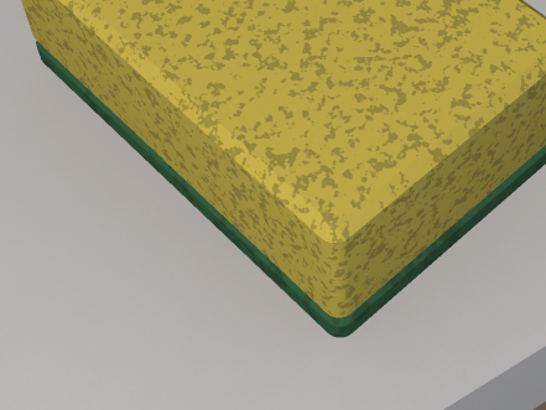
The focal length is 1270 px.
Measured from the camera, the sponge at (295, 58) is 20.1cm away.
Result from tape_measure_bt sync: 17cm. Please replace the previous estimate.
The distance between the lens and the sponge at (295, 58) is 17cm.
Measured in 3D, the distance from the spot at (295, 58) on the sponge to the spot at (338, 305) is 3.3cm.
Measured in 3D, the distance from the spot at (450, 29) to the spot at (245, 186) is 3.5cm.
